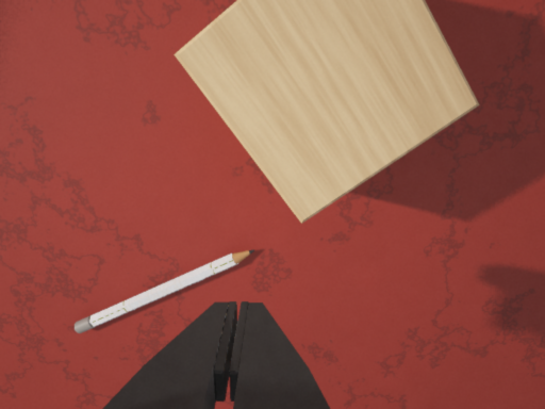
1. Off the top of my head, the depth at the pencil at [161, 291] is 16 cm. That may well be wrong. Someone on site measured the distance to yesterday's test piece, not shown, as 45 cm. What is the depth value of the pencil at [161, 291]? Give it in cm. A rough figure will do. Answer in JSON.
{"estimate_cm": 18}
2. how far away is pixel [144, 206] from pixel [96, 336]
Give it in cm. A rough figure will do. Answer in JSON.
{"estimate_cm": 9}
